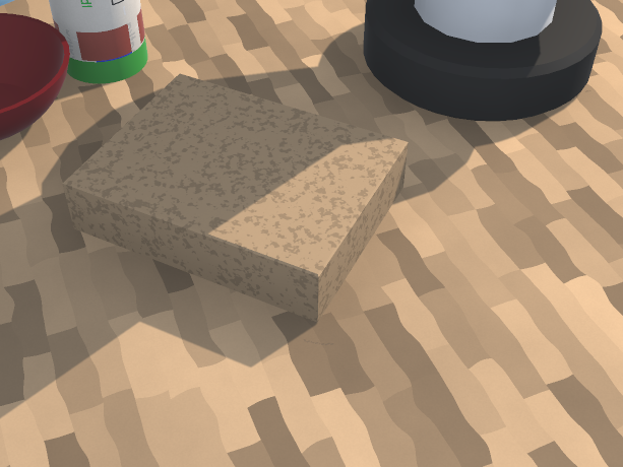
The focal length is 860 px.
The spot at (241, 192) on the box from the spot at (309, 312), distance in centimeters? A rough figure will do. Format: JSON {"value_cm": 6}
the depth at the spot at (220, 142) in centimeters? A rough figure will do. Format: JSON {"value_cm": 42}
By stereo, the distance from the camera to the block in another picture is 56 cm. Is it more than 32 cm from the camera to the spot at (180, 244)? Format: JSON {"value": true}
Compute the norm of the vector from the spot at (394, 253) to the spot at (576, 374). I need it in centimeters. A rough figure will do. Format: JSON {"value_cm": 10}
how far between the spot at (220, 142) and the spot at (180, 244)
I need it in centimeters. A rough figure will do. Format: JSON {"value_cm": 6}
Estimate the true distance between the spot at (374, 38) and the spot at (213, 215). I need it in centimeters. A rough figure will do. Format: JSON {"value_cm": 17}
